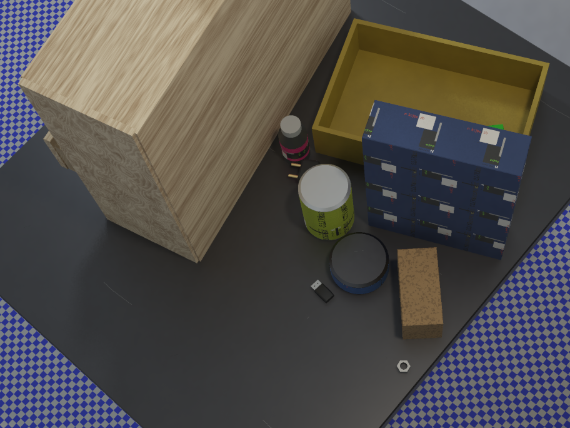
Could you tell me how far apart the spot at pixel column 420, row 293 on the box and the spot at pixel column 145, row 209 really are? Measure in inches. 15.4 inches
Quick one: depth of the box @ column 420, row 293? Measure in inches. 54 inches
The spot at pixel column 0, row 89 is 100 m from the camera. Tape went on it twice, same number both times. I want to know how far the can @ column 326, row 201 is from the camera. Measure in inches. 54.7 inches
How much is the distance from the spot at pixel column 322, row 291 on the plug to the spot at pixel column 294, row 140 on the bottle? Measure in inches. 8.9 inches
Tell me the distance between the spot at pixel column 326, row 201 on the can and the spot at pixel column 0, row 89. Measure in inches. 56.5 inches
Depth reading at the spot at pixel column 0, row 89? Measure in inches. It looks closer to 100.8 inches, so I'd double-check that 100 m.
